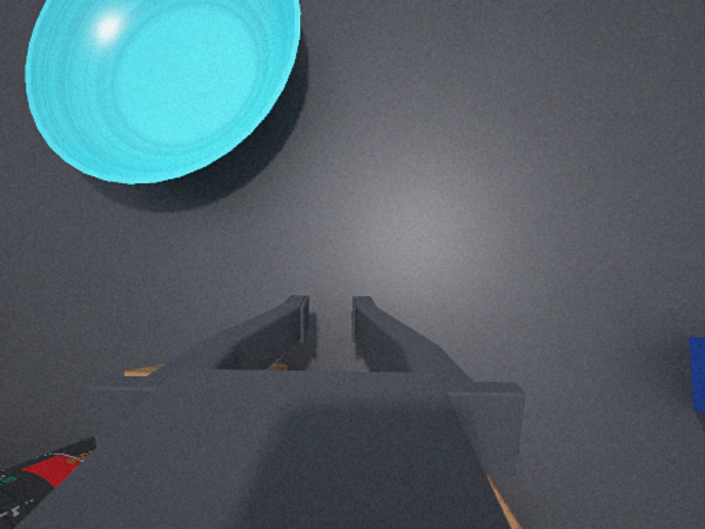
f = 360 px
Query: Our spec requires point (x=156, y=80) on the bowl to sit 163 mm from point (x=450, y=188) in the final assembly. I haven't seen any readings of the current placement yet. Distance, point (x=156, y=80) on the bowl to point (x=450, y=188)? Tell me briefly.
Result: As the crow flies, point (x=156, y=80) on the bowl to point (x=450, y=188) is 198 mm.
